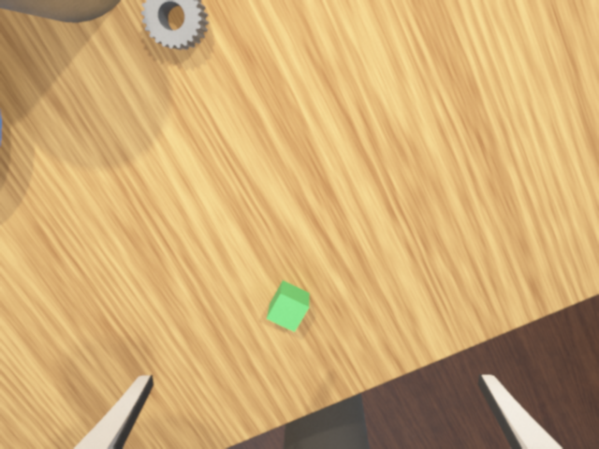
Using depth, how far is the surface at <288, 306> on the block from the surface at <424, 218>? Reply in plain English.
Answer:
Estimated: 9.7 centimetres.
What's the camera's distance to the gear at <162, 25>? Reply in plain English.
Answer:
Roughly 23.1 centimetres from the viewpoint.
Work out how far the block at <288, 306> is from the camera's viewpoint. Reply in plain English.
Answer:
It's roughly 27.5 centimetres from the lens.
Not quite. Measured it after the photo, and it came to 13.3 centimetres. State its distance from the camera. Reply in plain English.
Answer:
13.3 centimetres, as you mentioned.
